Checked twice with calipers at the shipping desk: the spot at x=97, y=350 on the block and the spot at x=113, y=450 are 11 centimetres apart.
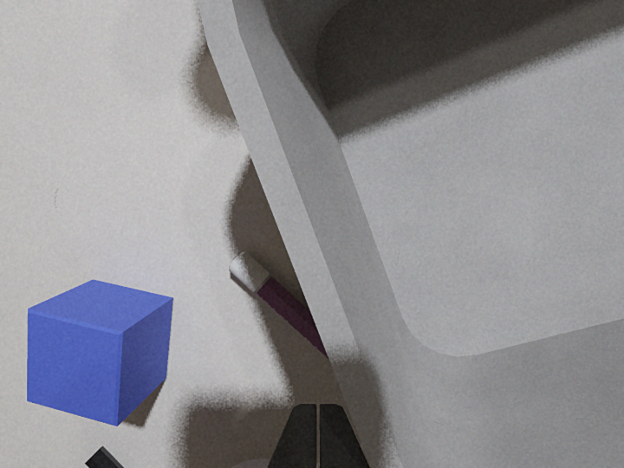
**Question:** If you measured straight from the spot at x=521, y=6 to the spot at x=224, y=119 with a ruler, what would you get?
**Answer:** I get 13.9 centimetres.

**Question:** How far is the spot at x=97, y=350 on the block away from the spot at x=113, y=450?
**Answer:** It's 11 centimetres, as stated.

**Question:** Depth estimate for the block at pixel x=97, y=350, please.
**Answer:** That's 20.7 centimetres.

